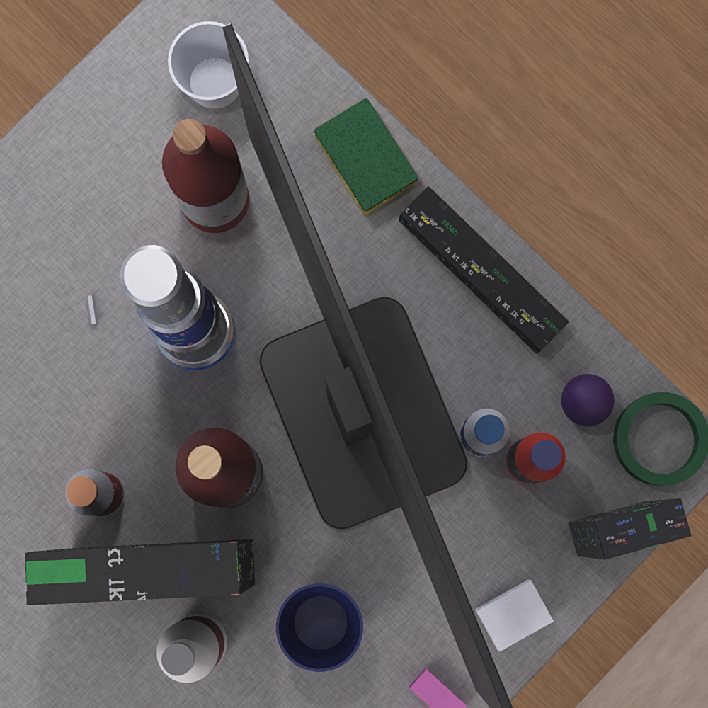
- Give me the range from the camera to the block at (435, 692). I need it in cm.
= 174
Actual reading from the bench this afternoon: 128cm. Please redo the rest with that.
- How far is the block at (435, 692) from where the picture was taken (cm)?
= 128
